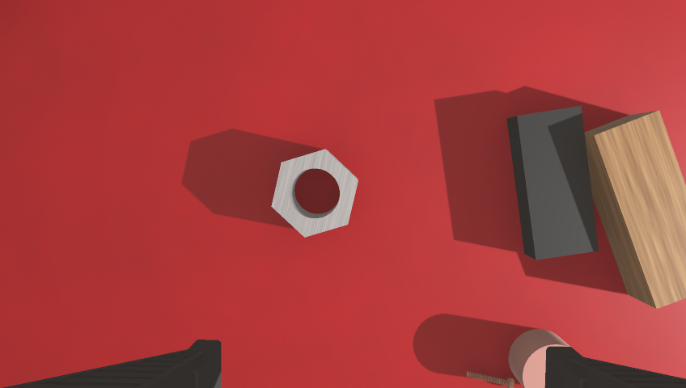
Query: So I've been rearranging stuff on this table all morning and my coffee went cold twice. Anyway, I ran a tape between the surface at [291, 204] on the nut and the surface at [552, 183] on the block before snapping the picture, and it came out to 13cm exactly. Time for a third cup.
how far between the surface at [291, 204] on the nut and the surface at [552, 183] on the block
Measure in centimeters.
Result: 13cm
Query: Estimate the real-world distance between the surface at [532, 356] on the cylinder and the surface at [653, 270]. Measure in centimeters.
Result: Around 7.1cm
